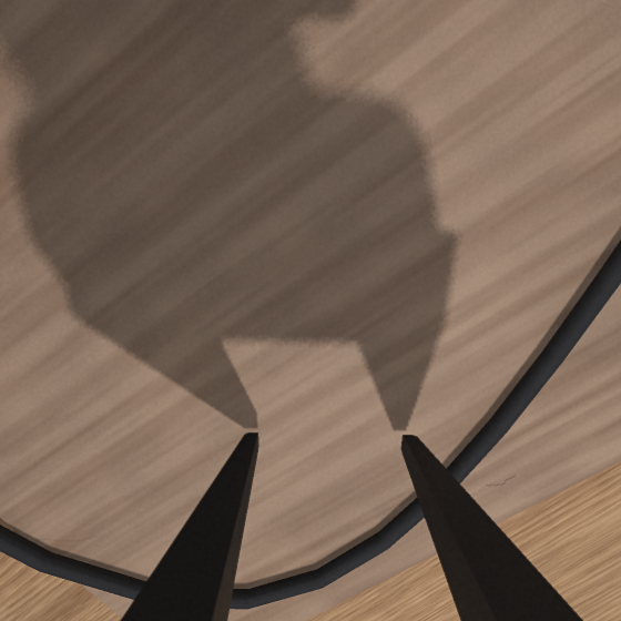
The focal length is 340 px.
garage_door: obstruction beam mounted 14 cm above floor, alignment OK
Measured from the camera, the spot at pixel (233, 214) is 10.6 cm away.
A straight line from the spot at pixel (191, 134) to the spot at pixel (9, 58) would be 5.1 cm long.
